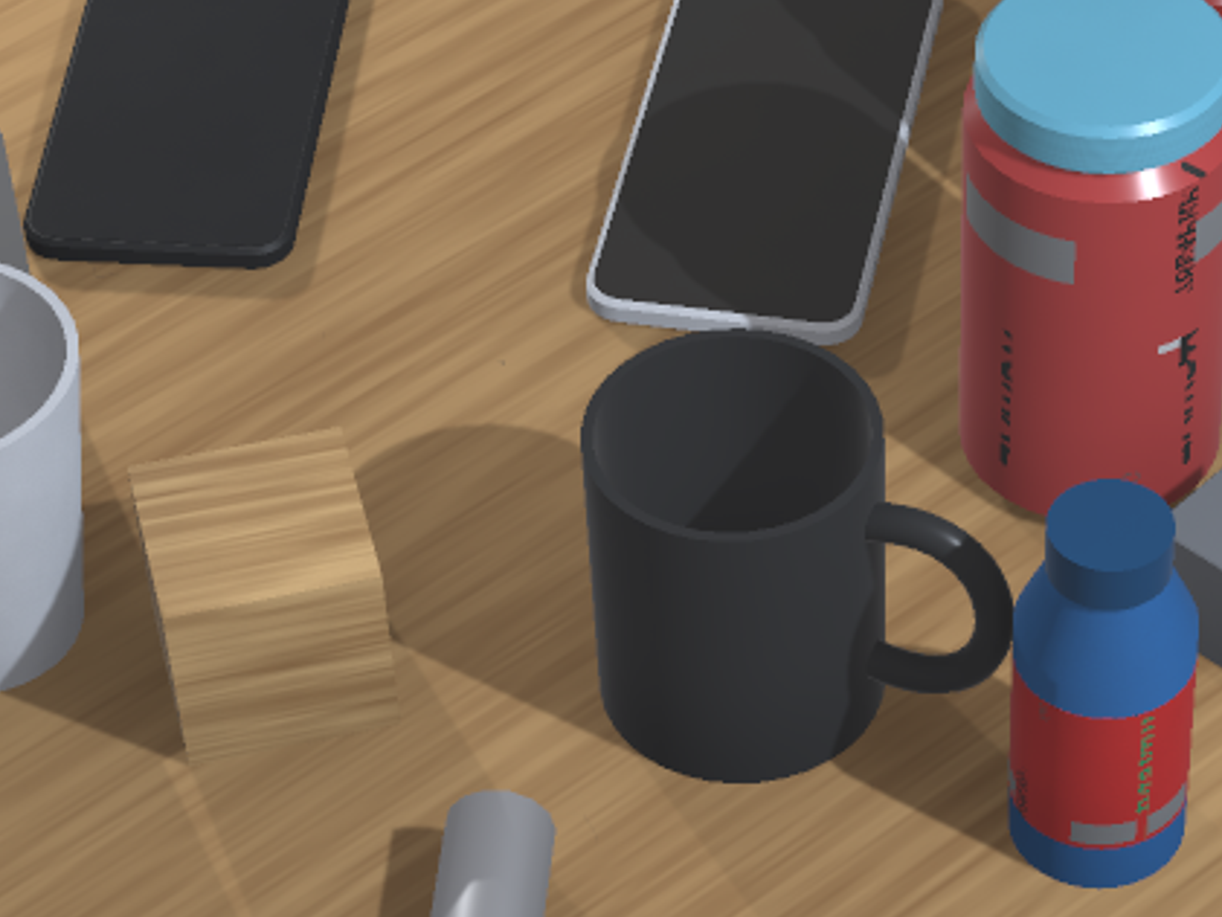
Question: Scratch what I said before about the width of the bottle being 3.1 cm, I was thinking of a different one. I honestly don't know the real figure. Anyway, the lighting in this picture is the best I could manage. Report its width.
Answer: Roughly 4.3 cm

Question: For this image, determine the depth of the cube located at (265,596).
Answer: Roughly 109.8 cm

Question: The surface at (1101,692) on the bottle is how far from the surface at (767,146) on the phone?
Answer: Roughly 28.6 cm

